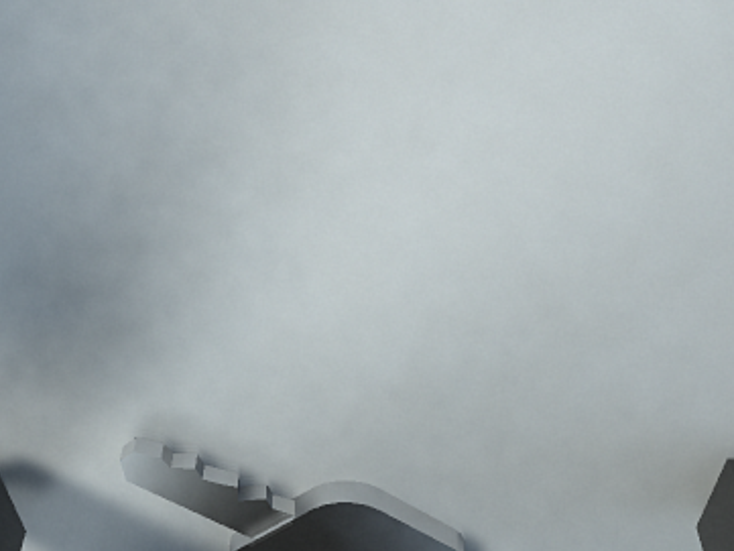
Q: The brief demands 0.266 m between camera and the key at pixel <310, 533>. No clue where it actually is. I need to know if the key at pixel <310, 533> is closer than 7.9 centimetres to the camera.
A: no
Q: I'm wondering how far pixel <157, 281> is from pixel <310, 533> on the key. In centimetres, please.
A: approximately 4.5 centimetres
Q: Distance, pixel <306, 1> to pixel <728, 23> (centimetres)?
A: approximately 3.2 centimetres
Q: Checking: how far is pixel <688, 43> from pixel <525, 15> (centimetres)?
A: approximately 1.3 centimetres
